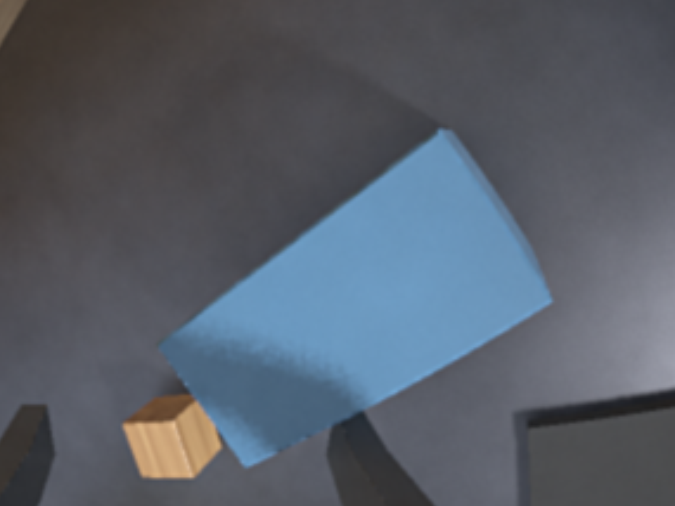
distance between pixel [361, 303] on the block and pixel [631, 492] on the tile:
13 cm
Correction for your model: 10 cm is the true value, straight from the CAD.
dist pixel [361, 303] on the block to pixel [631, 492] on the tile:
10 cm
